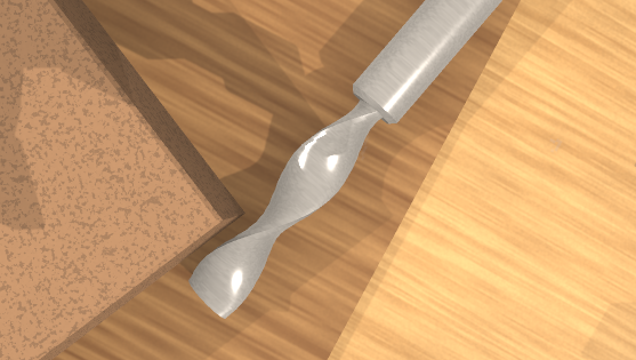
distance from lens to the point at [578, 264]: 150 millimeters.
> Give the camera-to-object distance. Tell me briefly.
150 millimeters from the camera.
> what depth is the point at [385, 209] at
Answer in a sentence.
That's 151 millimeters.
